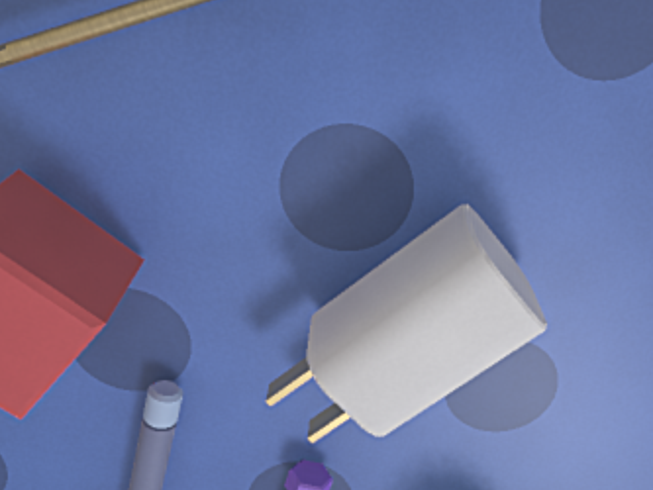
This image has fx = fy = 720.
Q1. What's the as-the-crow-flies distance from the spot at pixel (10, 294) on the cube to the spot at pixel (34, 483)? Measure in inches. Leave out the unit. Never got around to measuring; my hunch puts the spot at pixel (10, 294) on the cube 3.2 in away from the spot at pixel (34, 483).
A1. 3

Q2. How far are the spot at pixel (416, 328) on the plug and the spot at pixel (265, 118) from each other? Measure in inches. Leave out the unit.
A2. 1.9

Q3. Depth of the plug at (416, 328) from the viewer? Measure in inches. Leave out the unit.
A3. 5

